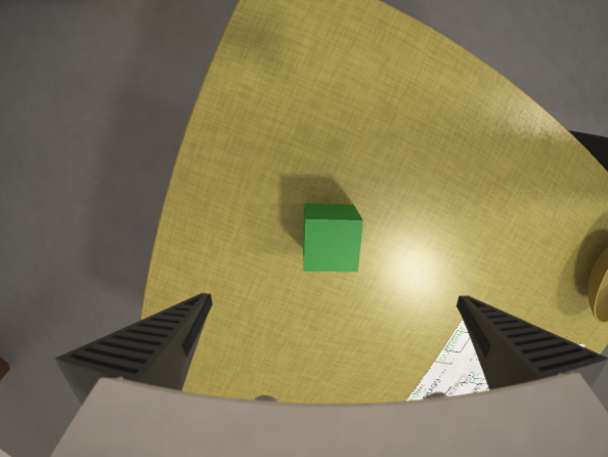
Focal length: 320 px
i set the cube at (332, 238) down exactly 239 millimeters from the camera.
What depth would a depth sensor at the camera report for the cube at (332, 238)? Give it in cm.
23.9 cm
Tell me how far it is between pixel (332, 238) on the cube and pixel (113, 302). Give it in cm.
136.8 cm
